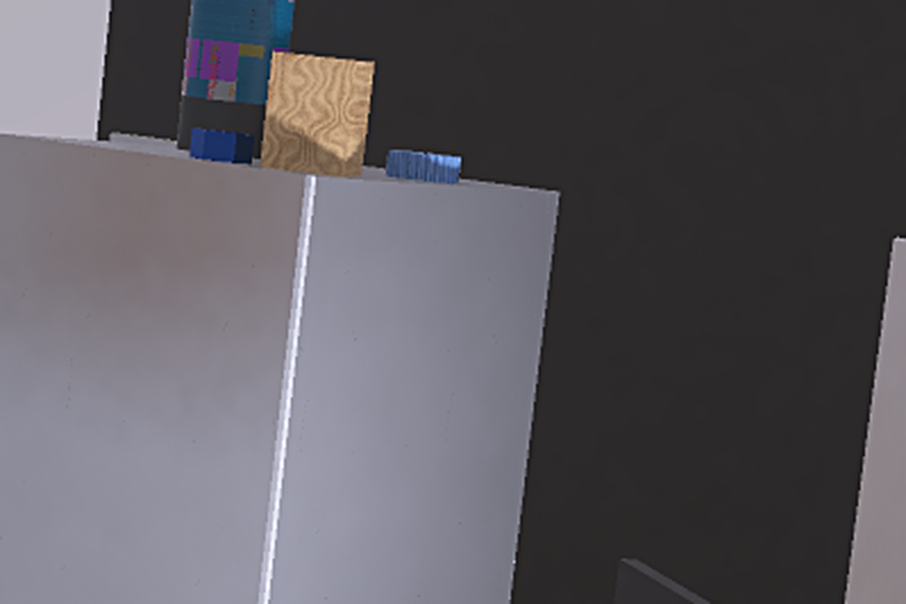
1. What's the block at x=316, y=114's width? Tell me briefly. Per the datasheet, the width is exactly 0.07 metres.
Width-wise, the block at x=316, y=114 comes in at 0.07 metres.
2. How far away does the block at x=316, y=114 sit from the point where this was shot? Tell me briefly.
The range from the camera to the block at x=316, y=114 is 2.44 metres.
